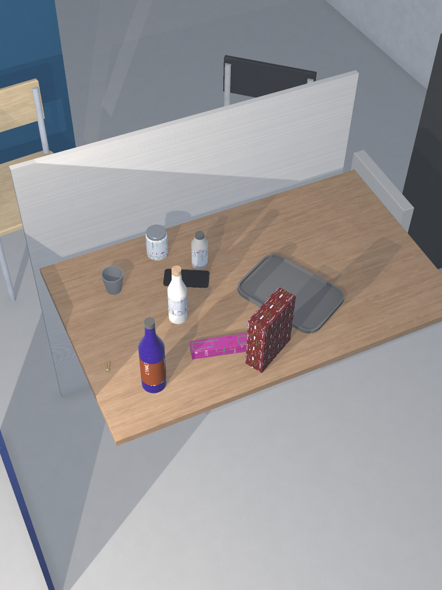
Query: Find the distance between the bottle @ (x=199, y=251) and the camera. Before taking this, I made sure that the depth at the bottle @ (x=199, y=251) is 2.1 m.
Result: 2.1 m
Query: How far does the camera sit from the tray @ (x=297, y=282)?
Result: roughly 2.1 m
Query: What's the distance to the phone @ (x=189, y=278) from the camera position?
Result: roughly 2.1 m
